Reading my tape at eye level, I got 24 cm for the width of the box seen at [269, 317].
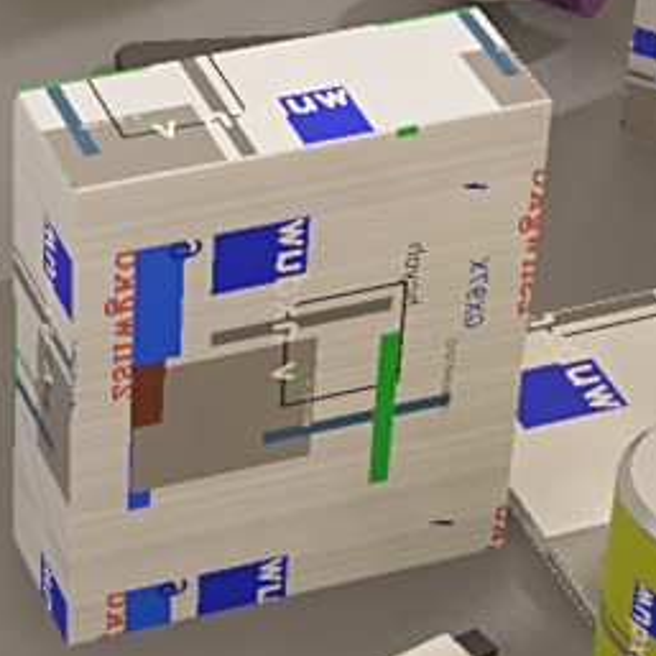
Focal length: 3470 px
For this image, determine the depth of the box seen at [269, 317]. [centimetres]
154.6 cm

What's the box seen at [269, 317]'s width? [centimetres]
24 cm

